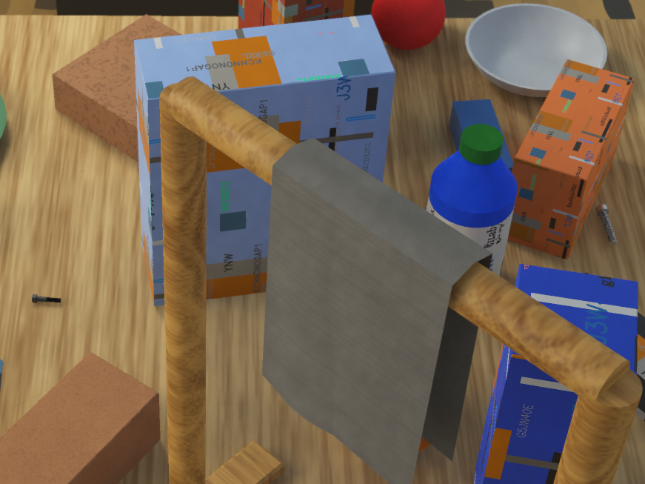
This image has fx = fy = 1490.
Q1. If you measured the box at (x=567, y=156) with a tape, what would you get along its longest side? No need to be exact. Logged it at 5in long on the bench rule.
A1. 5in

